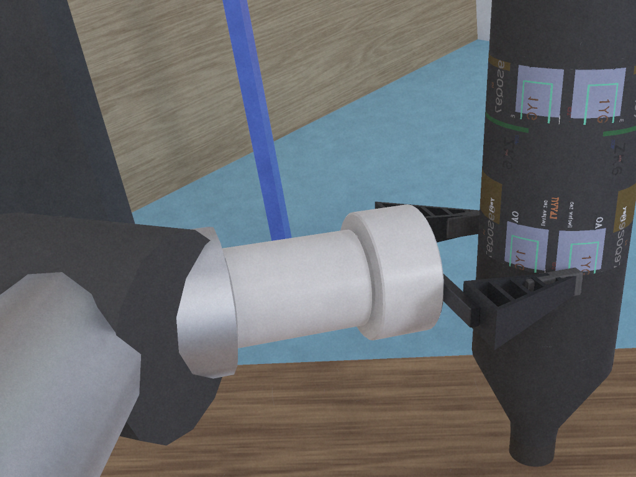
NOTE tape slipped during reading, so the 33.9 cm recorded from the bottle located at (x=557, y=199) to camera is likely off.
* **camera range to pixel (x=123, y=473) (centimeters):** 66.8
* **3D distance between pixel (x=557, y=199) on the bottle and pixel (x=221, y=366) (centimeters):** 19.9
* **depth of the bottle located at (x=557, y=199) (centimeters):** 43.6
